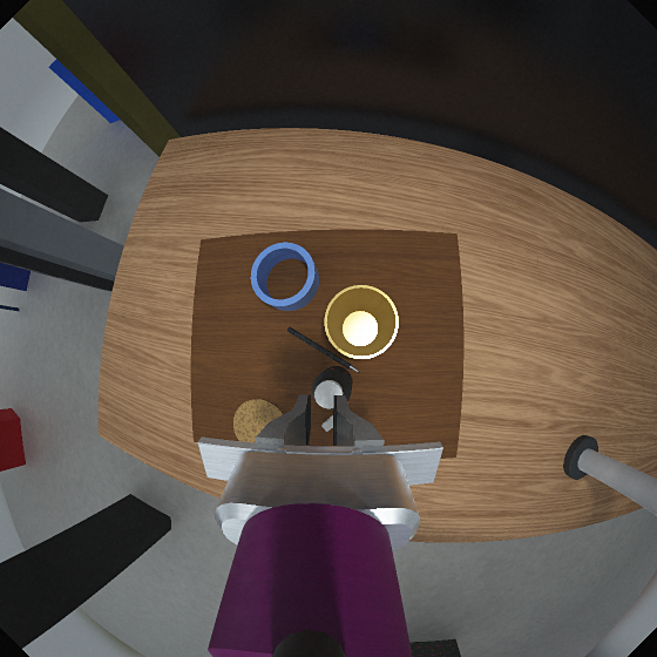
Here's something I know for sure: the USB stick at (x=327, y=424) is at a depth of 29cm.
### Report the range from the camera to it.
29cm

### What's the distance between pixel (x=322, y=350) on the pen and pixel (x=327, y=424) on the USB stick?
roughly 8.2cm

